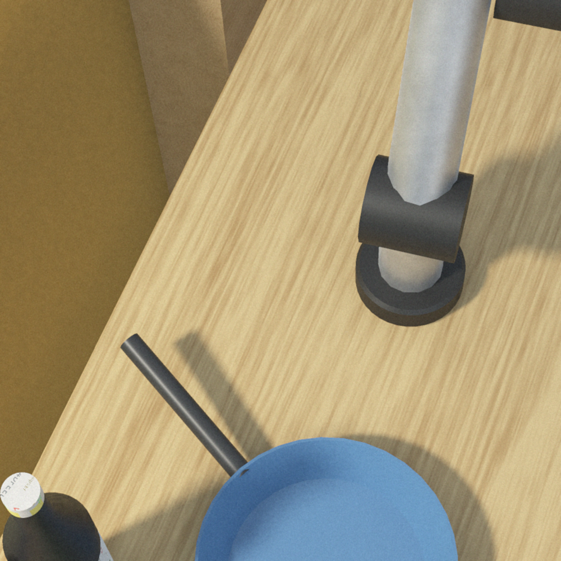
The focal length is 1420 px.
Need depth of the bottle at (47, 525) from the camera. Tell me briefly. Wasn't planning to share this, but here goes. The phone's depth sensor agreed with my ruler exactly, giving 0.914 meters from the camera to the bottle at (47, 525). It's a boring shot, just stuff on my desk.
The bottle at (47, 525) sits 0.914 meters from the camera.
